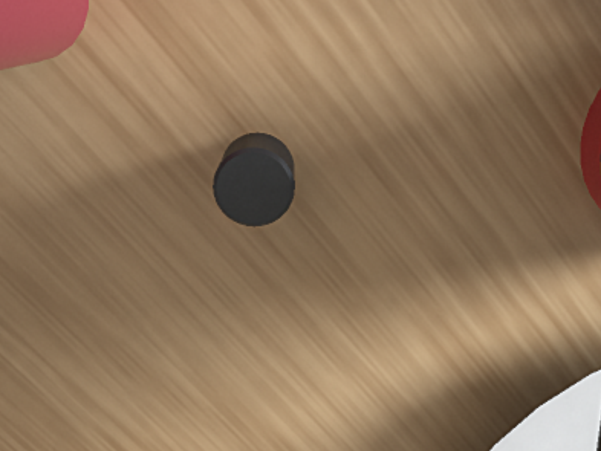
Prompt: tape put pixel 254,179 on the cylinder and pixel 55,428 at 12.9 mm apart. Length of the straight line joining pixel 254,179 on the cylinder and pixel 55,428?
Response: That 12.9 mm doesn't fit this picture. I'd estimate 12.9 cm.

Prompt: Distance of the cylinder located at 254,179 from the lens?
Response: about 18.8 cm

